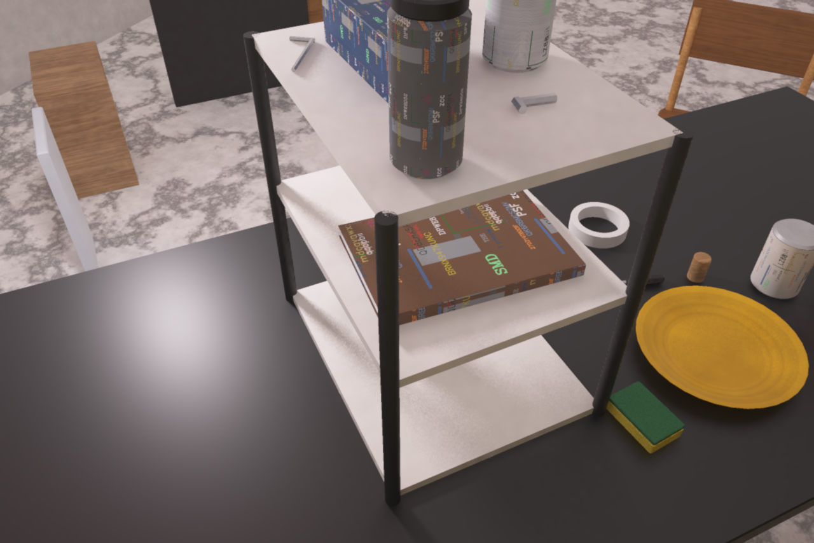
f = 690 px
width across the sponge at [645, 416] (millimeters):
61
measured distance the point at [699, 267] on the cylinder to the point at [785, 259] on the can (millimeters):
121
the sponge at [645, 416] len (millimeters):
88
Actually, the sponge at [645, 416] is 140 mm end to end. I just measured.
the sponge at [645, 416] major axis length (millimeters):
140
